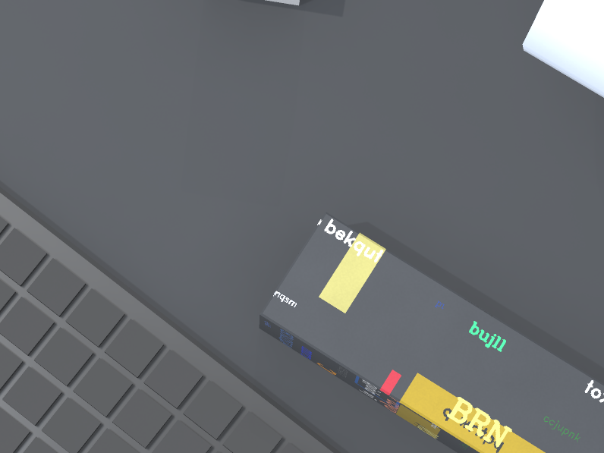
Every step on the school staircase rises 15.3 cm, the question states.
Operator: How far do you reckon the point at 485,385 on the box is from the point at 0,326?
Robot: 18.4 cm
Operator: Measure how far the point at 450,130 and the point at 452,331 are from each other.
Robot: 9.2 cm
